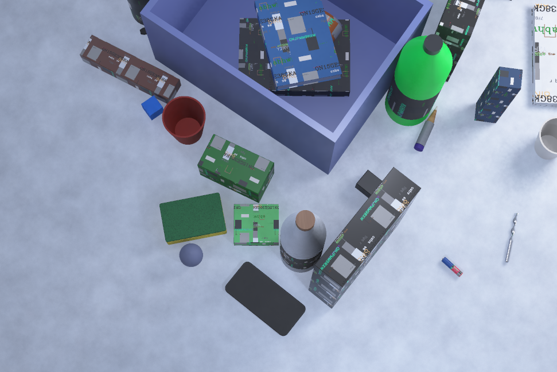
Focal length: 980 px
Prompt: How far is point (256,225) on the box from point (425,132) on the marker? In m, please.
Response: 0.36

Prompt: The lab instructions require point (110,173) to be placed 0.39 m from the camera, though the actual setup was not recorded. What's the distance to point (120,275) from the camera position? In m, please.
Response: 1.79

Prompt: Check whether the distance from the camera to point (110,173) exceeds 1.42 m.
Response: Yes.

